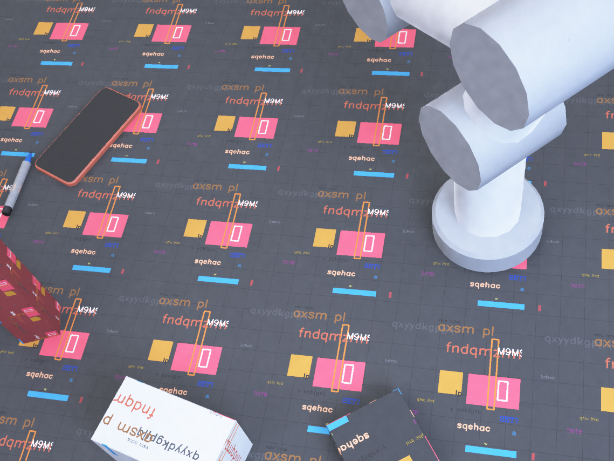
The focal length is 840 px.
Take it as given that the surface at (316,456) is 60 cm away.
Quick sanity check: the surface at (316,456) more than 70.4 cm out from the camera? No.
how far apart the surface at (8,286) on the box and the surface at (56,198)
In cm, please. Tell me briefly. 16.3 cm
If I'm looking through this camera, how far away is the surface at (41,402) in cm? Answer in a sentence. It's 65.6 cm away.
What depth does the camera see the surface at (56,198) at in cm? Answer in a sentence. It's 76 cm away.
